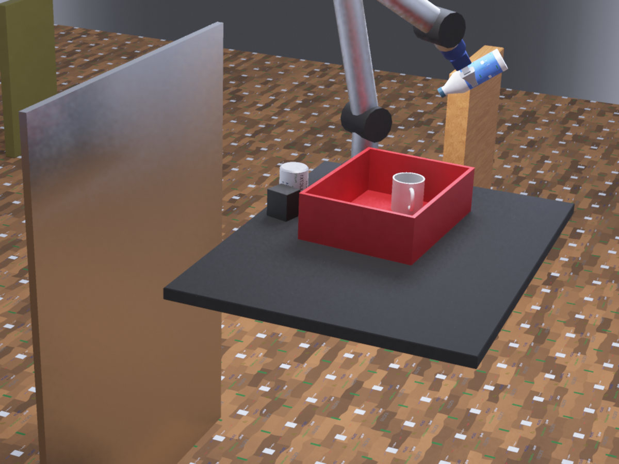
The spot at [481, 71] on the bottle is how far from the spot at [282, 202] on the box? Around 0.78 m.
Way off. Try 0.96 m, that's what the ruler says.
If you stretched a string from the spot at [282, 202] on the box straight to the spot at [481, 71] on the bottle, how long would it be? 0.96 m.
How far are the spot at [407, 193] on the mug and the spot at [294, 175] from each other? Around 0.36 m.
